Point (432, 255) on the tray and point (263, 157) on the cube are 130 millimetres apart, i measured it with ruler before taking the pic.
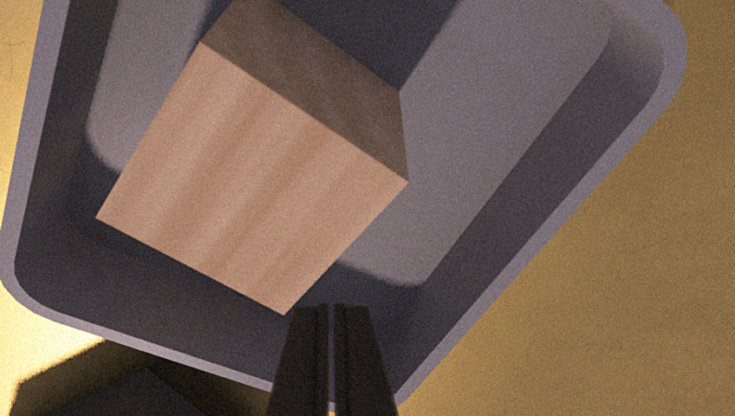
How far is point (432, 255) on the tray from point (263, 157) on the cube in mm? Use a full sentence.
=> The vector from point (432, 255) on the tray to point (263, 157) on the cube has a length of 130 millimetres.
